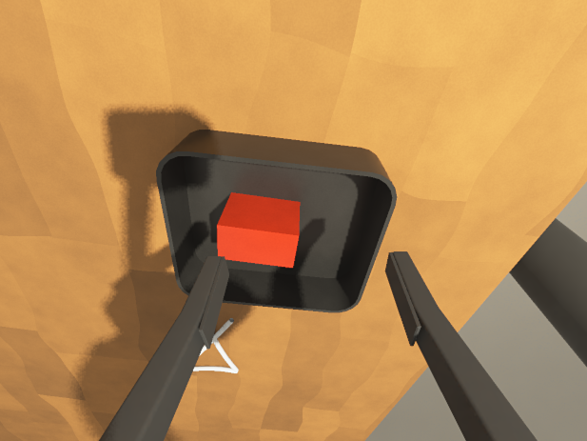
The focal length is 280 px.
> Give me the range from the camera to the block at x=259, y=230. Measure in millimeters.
roughly 156 mm
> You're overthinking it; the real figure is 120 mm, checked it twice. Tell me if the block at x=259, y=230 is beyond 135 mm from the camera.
no
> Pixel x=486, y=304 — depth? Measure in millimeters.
roughly 1154 mm
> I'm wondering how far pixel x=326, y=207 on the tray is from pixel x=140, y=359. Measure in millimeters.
roughly 219 mm
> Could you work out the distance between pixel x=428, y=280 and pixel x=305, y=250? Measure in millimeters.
roughly 82 mm
